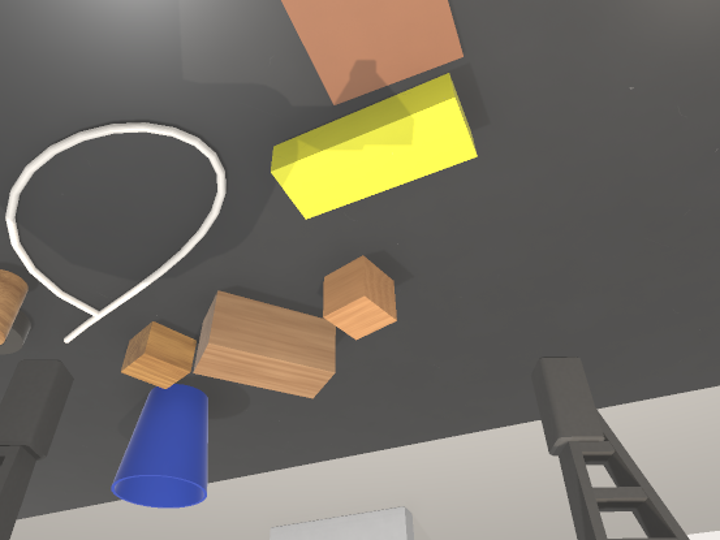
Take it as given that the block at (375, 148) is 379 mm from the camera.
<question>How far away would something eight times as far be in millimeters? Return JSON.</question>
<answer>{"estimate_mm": 3032}</answer>
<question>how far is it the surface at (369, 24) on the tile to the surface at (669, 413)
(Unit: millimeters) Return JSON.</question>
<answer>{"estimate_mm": 3025}</answer>
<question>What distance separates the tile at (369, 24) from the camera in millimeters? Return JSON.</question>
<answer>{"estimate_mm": 341}</answer>
